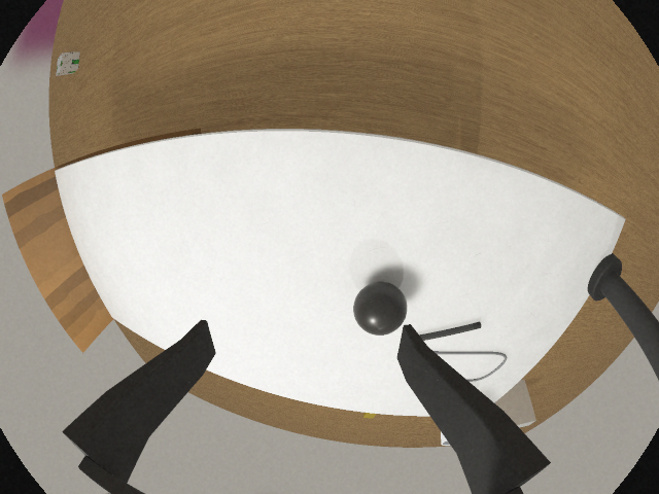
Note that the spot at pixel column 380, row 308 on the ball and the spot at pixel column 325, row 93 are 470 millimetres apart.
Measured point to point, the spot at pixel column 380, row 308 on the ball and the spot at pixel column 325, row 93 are 470 millimetres apart.
